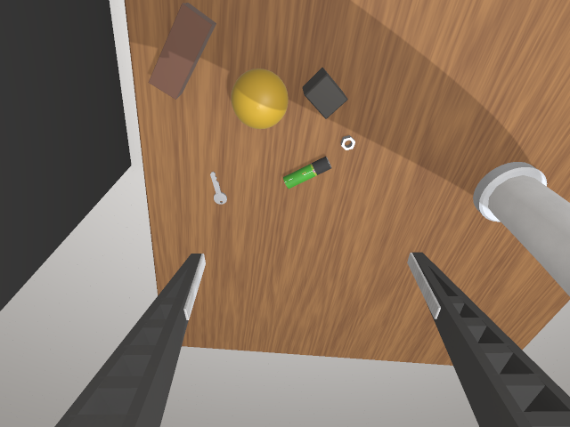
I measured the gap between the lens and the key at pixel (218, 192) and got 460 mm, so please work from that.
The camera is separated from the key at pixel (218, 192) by 460 mm.
